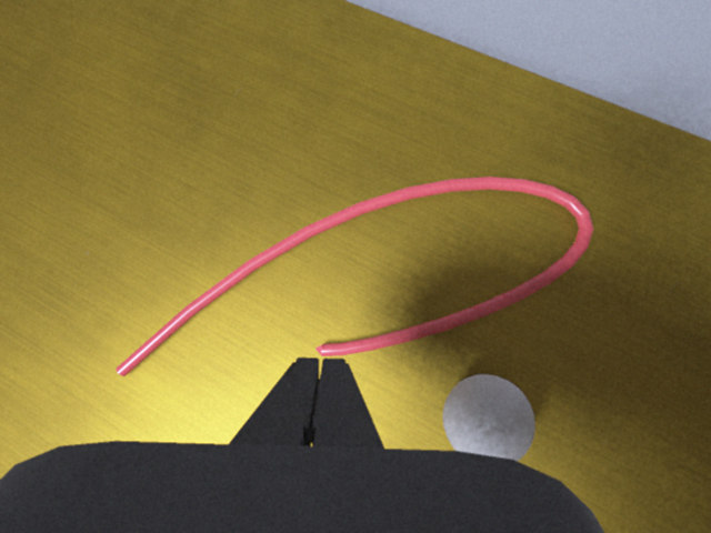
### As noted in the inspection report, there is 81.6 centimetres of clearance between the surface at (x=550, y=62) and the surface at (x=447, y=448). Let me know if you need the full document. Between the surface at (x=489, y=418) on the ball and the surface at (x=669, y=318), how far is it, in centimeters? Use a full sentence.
Measured point to point, the surface at (x=489, y=418) on the ball and the surface at (x=669, y=318) are 12.8 centimetres apart.

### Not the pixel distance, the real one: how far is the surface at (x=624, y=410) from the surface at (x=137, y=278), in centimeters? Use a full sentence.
Going straight from the surface at (x=624, y=410) to the surface at (x=137, y=278) covers 30.5 centimetres.

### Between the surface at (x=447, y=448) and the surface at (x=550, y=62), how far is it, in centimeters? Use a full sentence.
The distance from the surface at (x=550, y=62) to the surface at (x=447, y=448) is 81.6 centimetres.

